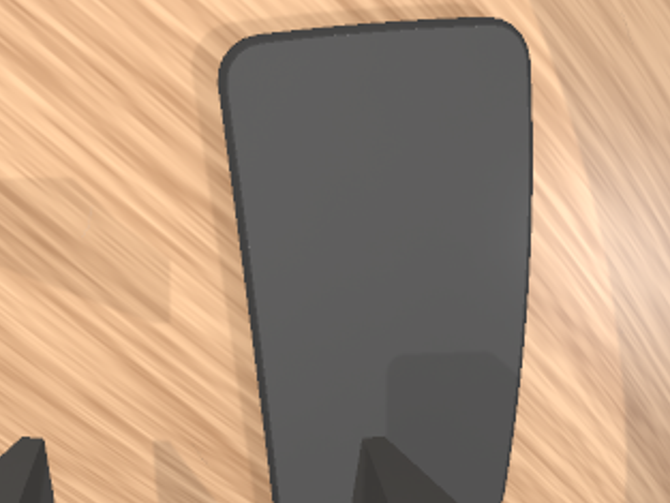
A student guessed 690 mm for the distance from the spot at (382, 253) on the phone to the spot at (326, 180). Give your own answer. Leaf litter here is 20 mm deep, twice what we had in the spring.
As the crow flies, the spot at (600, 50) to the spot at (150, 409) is 153 mm.
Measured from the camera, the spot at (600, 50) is 150 mm away.
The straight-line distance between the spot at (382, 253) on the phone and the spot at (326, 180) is 22 mm.
